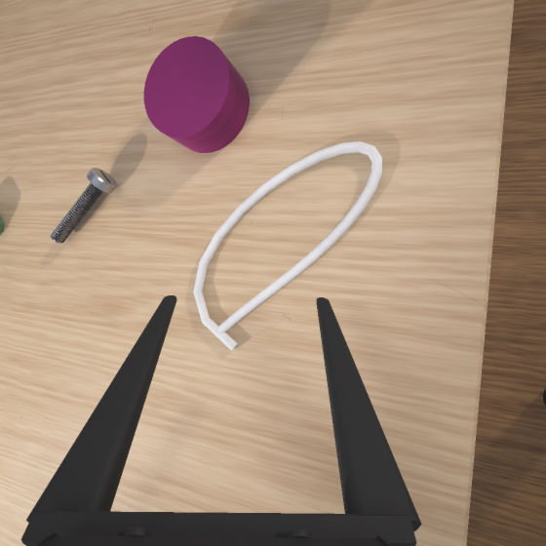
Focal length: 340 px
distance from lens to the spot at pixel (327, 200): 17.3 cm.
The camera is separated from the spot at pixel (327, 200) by 17.3 cm.
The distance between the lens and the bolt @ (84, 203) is 21.3 cm.
